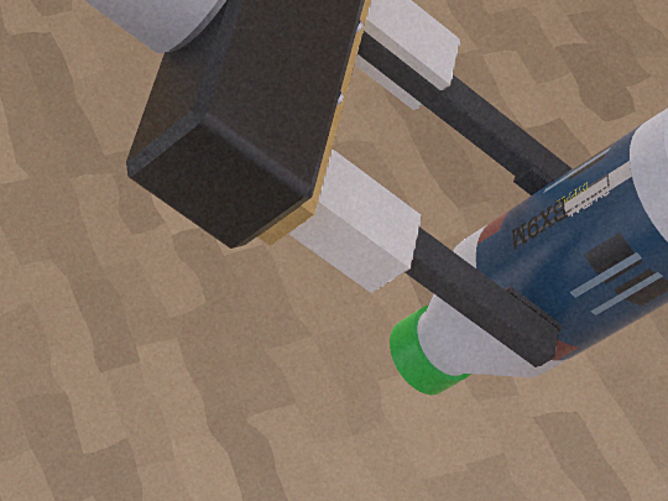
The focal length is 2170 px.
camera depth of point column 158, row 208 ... 254 centimetres.
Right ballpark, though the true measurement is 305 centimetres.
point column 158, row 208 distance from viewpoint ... 305 centimetres.
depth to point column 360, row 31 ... 84 centimetres.
